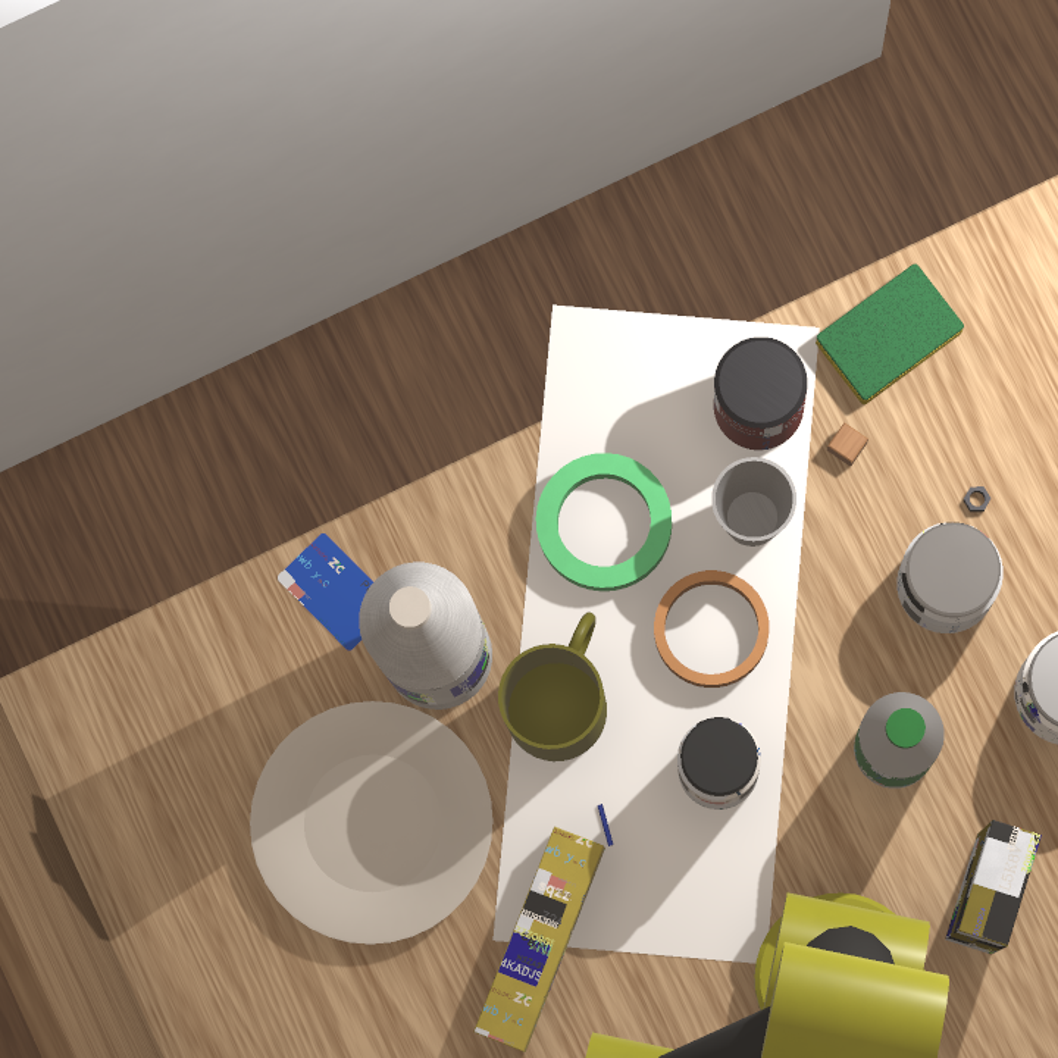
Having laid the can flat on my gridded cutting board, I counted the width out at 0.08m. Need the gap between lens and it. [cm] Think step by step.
Real size ~ 8.0 cm (given)
Opposite edges: (714, 393), (805, 393)
Apparent size = 805 - 714 = 91 px
Focal length ~ 3820 px
Depth = focal length * real size / apparent size = 3820 * 8.0 / 91 = 335.8 cm
